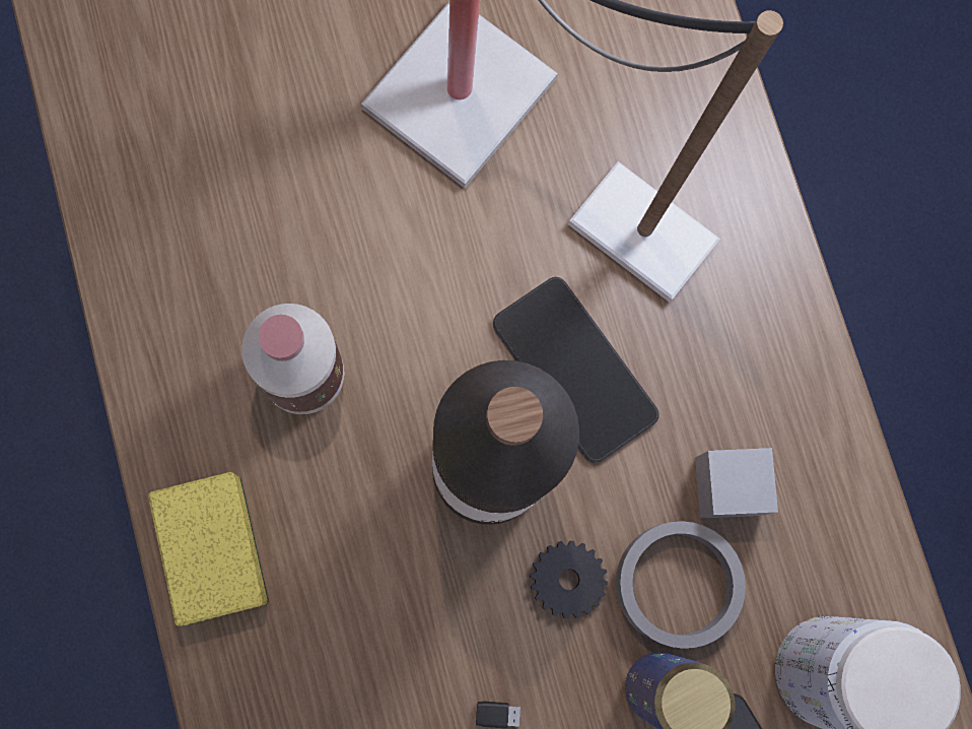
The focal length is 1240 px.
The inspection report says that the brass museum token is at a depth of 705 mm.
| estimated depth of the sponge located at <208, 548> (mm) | 924 |
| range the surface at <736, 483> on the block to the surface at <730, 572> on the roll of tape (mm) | 70 |
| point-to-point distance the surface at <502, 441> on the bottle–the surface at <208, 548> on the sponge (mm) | 338 |
